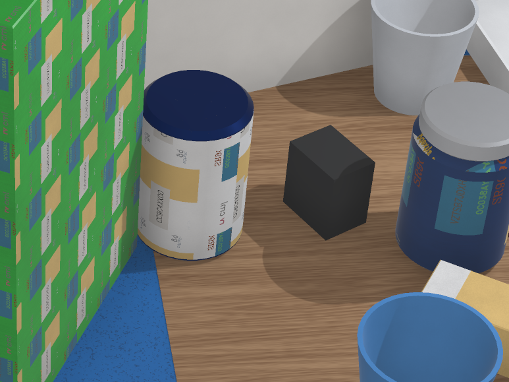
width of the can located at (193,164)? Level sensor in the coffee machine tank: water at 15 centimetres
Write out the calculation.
Depth: about 110.8 cm
Opposite edges: (141, 163), (247, 168)
Size in the image = sqrt((247 - 141)^2 + (168 - 163)^2) = 106 px
Focal length: about 1700 px
True size = depth * size in the image / focal length = 110.8 * 106 / 1700 = 6.9 cm
